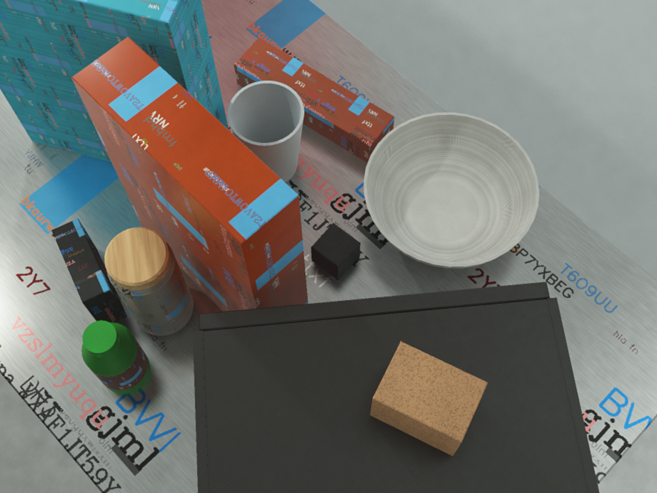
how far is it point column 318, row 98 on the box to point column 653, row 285 Approx. 401 mm.
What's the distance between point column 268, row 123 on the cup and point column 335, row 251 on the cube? Approx. 165 mm.
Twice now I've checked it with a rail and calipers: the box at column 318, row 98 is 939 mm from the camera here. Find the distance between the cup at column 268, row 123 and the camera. Approx. 925 mm.
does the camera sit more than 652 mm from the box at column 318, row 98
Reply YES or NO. YES.
